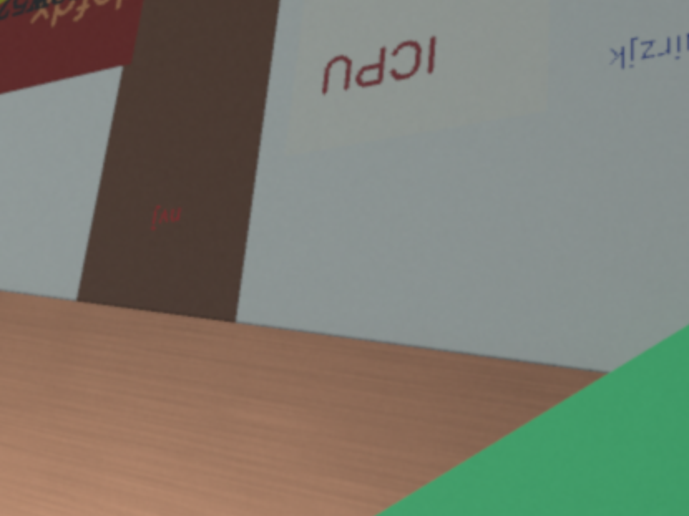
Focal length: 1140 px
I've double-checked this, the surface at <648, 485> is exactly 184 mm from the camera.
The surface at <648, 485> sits 184 mm from the camera.
